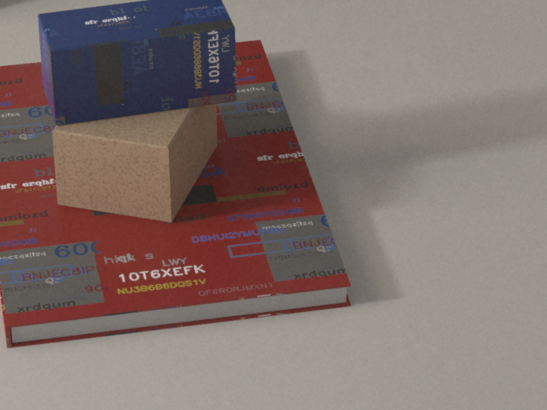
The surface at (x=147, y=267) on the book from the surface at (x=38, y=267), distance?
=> 4.6 centimeters.
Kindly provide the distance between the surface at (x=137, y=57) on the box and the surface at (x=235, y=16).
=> 19.8 centimeters.
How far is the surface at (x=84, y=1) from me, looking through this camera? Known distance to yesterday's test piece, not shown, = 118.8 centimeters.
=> 120 centimeters.
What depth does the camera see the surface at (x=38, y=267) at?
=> 98.2 centimeters.
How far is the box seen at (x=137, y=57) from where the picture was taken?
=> 99.3 centimeters.
